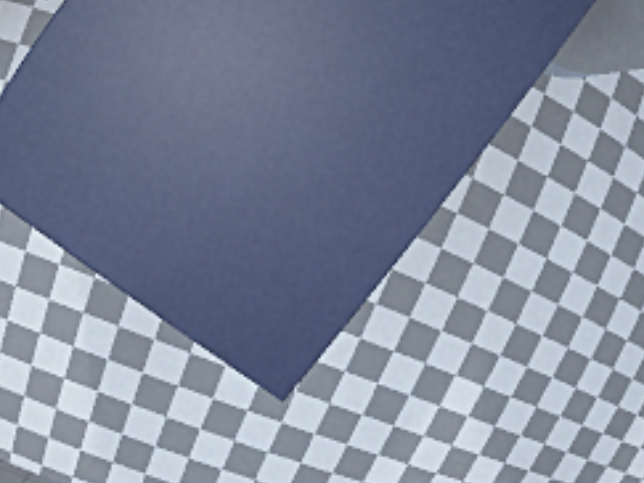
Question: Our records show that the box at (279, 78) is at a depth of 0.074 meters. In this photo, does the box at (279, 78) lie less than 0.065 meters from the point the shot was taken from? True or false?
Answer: false

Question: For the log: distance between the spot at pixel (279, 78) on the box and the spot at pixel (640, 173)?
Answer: 0.121 meters

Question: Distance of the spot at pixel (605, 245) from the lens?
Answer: 0.151 meters

